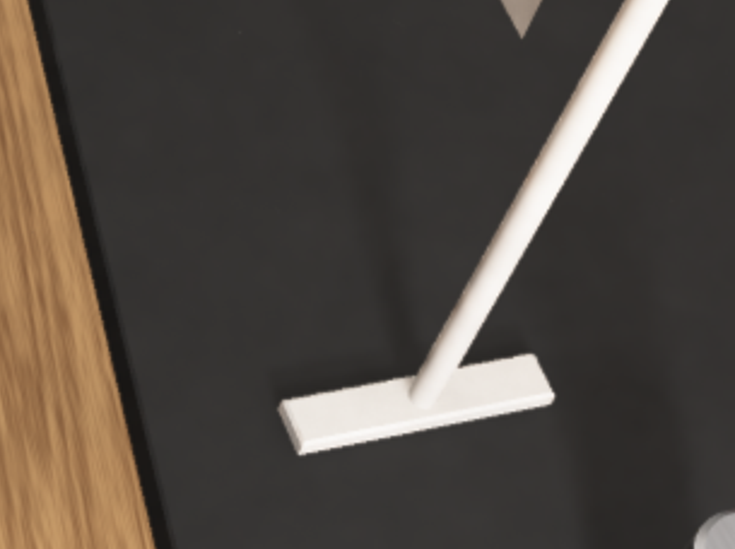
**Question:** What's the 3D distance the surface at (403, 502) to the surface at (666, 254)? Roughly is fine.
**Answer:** 0.3 m

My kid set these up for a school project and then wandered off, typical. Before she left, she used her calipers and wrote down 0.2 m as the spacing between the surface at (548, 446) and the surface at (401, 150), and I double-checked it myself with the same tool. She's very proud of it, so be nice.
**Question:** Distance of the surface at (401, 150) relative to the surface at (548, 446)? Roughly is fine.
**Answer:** 0.2 m

